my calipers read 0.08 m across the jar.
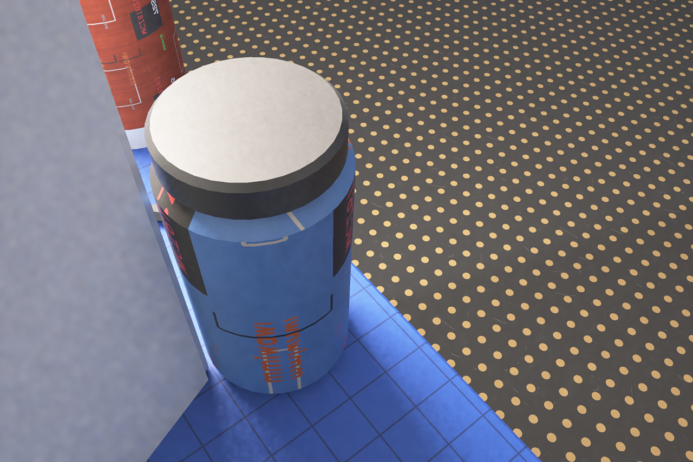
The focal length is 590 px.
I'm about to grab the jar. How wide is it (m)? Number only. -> 0.08
